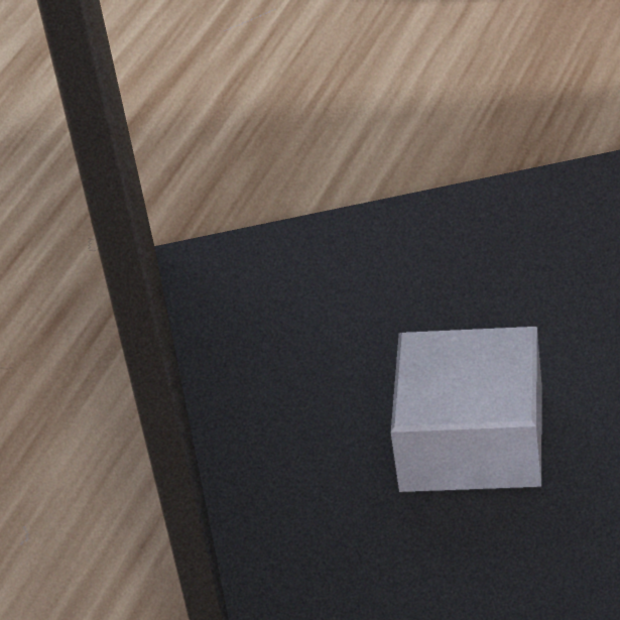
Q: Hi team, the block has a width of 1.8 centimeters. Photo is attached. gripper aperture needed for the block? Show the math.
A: Actual size = 1.8 cm (from the question)
Answer: 1.8 cm
